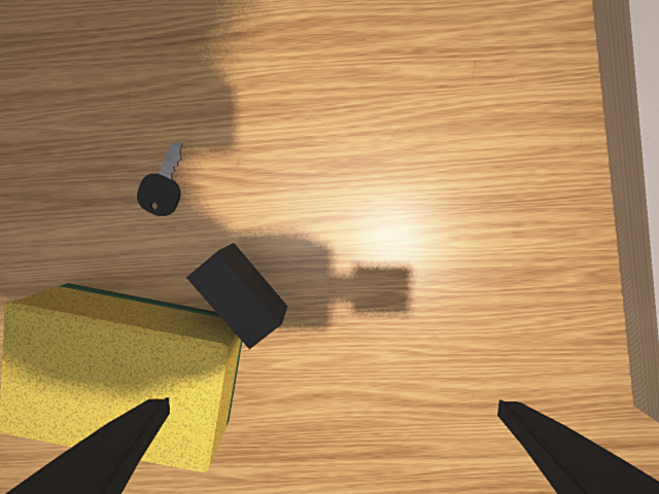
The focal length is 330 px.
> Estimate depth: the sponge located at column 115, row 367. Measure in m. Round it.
Around 0.15 meters.
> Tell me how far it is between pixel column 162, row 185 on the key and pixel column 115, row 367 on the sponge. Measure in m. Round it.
Around 0.09 meters.
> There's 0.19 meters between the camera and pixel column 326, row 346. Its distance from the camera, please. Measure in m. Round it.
0.19 meters.
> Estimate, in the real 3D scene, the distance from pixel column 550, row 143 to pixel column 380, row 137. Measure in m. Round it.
Around 0.09 meters.
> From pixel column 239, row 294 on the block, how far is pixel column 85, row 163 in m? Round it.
Around 0.11 meters.
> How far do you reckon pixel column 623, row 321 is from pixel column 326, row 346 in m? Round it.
Around 0.16 meters.
